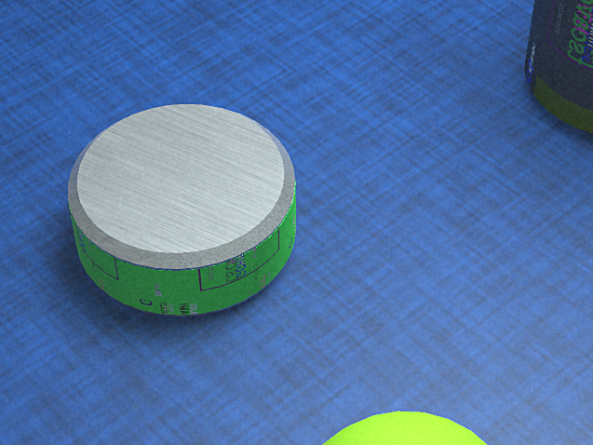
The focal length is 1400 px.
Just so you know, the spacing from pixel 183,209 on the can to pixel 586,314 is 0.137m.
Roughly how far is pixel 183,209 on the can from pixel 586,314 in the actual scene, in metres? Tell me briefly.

Going straight from pixel 183,209 on the can to pixel 586,314 covers 0.137m.

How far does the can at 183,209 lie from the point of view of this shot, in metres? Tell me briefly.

The can at 183,209 is at a depth of 0.451m.

